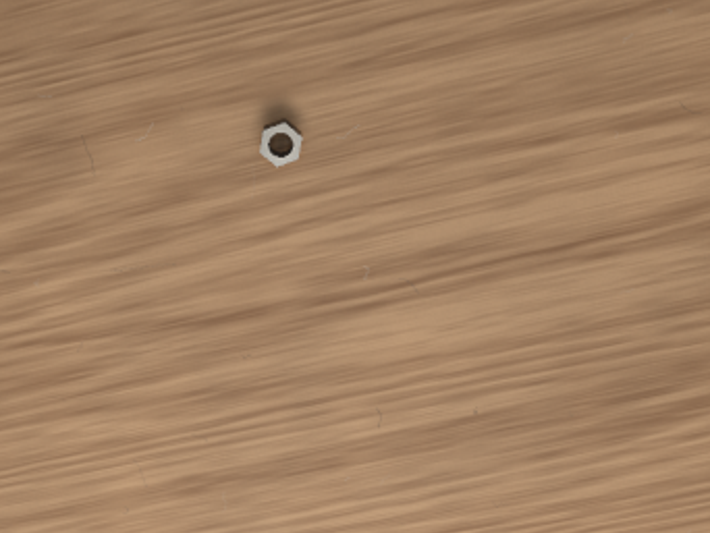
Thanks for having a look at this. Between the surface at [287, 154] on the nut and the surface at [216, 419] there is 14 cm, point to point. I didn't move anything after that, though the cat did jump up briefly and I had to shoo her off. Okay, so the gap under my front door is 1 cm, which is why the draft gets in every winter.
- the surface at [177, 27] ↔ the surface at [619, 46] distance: 18 cm.
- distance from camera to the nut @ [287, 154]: 45 cm.
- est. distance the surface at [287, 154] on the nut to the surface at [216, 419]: 14 cm.
